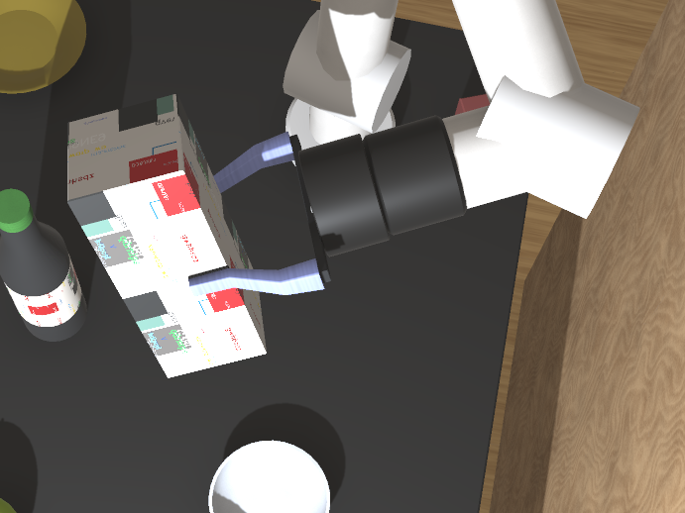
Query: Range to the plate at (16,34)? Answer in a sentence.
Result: It's 1.302 m away.
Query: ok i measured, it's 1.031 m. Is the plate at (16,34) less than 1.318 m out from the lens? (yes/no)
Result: yes
